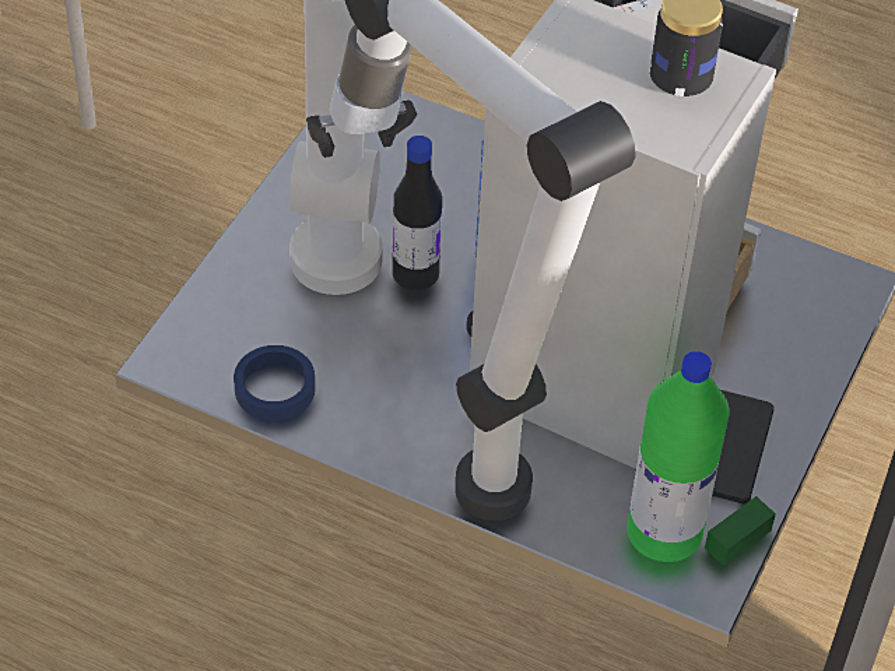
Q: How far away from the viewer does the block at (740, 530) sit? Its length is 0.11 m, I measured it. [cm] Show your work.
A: Real span ≈ 11.0 cm (as stated)
Endpoints: (710, 552), (769, 508)
Apparent span = sqrt((769 - 710)^2 + (552 - 508)^2) = 74 px
Focal length ≈ 2150 px
Distance from the camera = focal length * real span / apparent span = 2150 * 11.0 / 74 = 319.6 cm
